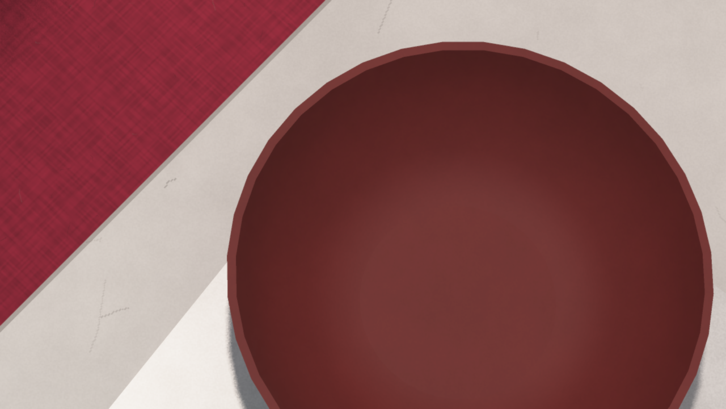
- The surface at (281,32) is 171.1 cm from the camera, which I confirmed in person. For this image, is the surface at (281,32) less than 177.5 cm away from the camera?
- yes
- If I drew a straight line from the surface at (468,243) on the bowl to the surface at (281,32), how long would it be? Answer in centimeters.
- around 76.7 cm
